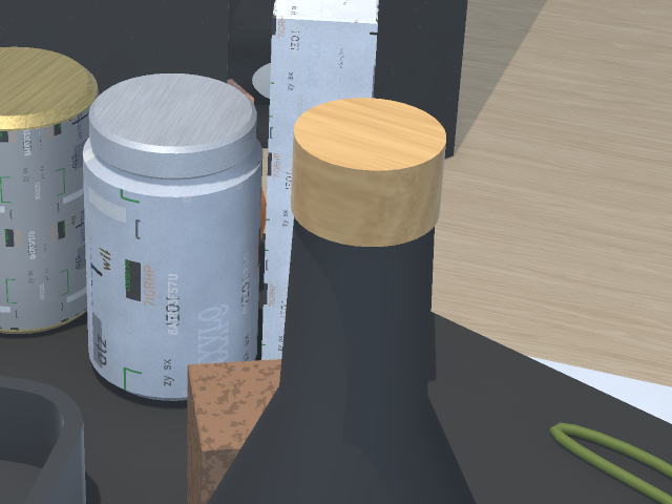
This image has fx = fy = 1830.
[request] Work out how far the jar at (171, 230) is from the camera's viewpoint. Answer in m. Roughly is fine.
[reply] 0.73 m
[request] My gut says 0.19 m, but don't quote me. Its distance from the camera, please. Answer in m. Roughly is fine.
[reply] 0.73 m
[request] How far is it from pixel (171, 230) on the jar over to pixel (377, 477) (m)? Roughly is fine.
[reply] 0.36 m
